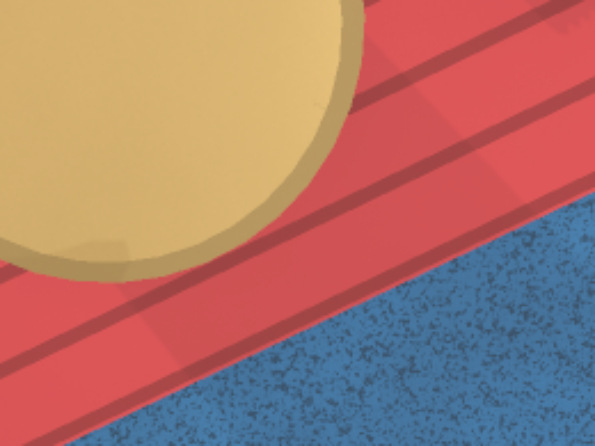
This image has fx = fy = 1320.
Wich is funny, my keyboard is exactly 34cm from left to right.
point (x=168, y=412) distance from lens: 31.1cm
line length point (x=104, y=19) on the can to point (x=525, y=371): 17.3cm
